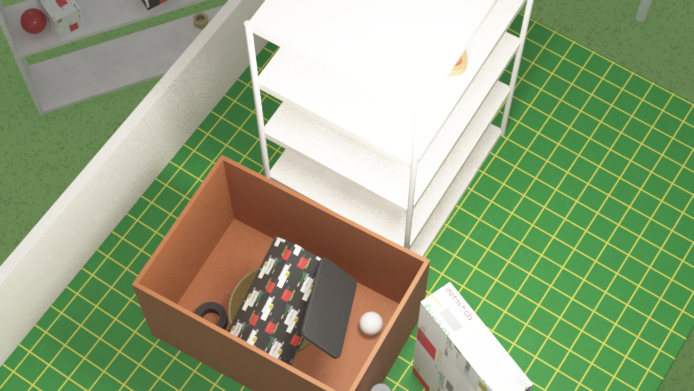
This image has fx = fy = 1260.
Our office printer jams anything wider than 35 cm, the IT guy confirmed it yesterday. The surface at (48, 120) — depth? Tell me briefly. Depth: 336 cm.
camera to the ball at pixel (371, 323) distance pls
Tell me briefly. I'd say 209 cm.
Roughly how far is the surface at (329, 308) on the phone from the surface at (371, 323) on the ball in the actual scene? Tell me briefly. Roughly 16 cm.
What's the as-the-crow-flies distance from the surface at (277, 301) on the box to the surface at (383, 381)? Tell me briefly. roughly 25 cm
